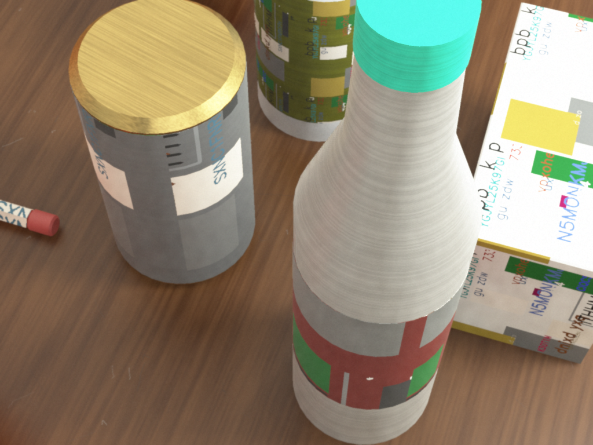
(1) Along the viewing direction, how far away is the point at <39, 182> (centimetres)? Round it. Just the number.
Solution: 49
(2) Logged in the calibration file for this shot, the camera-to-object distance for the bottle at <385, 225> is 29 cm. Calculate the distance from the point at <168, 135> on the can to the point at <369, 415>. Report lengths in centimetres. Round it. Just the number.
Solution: 13
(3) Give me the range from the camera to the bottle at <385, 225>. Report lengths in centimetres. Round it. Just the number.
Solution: 29
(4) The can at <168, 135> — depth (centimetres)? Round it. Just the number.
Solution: 36
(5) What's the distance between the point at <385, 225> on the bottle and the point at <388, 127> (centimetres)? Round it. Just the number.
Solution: 4
